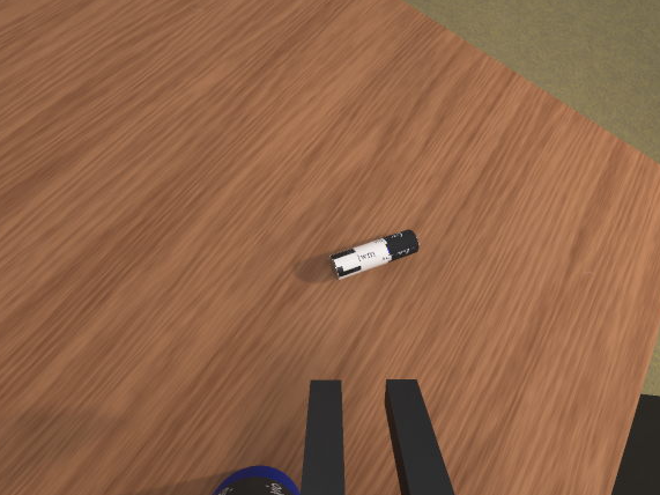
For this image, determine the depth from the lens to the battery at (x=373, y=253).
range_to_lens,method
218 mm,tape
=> 218 mm
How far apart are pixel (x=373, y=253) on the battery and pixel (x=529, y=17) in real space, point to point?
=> 2192 mm
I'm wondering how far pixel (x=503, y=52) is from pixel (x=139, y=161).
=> 1925 mm
